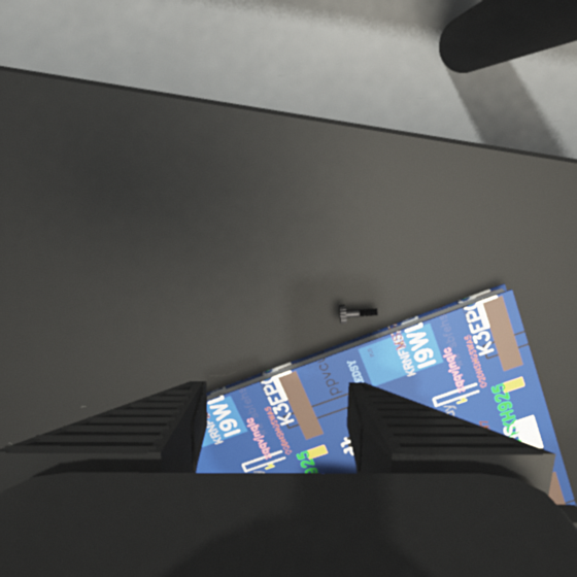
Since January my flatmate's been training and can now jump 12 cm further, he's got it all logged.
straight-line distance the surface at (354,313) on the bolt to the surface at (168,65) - 78.5 cm
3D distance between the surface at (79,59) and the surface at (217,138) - 79.6 cm
